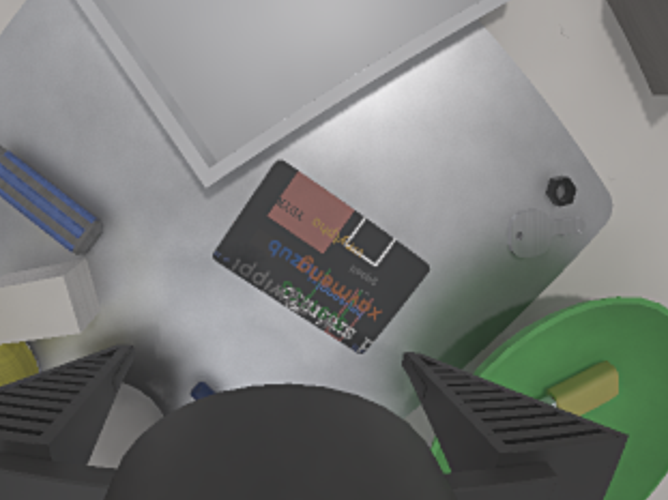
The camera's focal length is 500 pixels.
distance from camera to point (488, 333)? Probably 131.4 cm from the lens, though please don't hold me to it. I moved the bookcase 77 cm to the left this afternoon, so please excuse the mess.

24.4 cm.

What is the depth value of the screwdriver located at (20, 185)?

18.3 cm or so.

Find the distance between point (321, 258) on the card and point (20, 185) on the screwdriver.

Roughly 13.6 cm.

